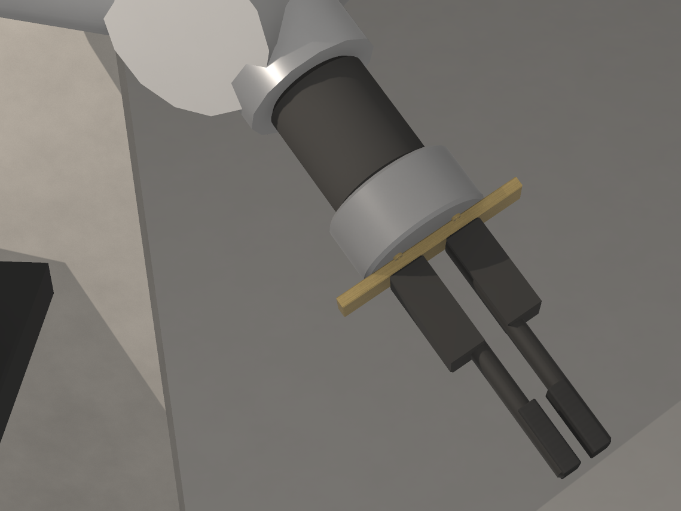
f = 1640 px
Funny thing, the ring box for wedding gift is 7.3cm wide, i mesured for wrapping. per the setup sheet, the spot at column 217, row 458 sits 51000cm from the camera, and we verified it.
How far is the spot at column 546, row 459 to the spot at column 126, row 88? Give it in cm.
It comes to 60.9cm.
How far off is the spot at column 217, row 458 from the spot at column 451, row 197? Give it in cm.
Somewhere around 140.8cm.
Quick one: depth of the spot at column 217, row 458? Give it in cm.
51000cm can't be right. It looks like about 213.1cm.
